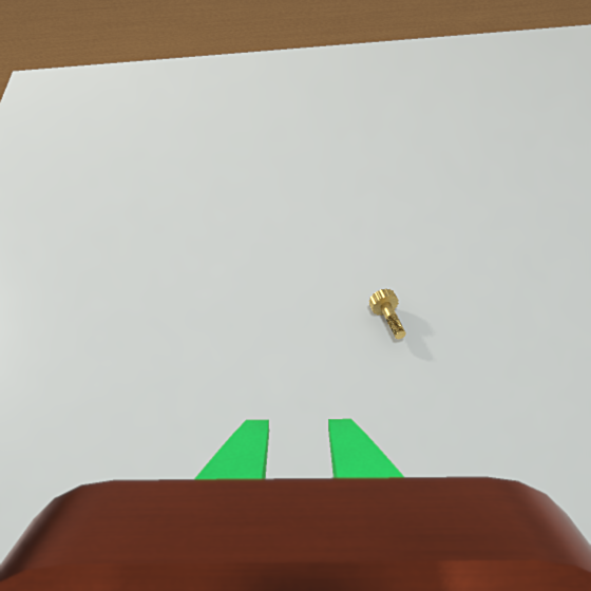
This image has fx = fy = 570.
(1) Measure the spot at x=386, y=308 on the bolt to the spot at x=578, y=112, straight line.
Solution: 367 millimetres
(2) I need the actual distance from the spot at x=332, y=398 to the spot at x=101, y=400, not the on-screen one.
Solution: 142 millimetres
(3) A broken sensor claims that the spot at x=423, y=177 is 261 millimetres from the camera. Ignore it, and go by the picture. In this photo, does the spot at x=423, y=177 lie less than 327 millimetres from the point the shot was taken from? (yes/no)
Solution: no
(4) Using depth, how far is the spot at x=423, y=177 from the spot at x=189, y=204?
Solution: 209 millimetres
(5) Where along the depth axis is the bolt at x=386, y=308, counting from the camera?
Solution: 380 millimetres
